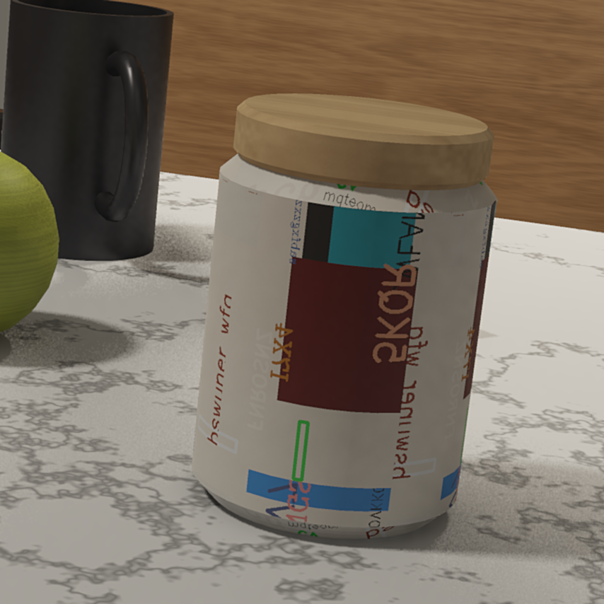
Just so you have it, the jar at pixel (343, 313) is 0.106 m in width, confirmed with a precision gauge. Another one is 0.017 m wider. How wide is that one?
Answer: Going by the figure you gave, it's 0.123 m.
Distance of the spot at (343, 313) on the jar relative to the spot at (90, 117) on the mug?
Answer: The spot at (90, 117) on the mug and the spot at (343, 313) on the jar are 0.45 m apart.
